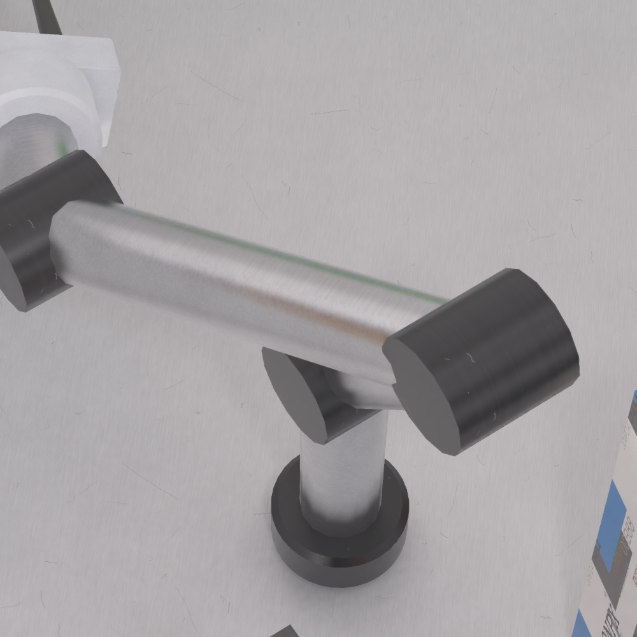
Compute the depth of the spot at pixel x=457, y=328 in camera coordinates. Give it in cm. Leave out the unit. 105.3
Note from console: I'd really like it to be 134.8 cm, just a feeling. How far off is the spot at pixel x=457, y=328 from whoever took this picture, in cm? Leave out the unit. 105.3
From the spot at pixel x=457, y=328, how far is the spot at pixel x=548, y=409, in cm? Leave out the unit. 40.6
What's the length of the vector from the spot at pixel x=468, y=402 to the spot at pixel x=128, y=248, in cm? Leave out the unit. 21.1
